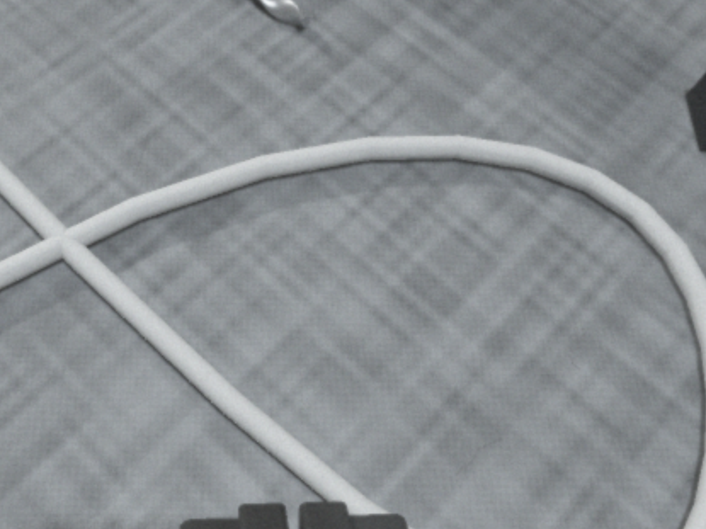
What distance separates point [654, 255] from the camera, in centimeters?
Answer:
23.3
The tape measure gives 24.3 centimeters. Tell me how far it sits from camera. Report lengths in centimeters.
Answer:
24.3
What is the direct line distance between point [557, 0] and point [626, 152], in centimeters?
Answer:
6.2
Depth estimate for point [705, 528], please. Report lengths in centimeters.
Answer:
20.2
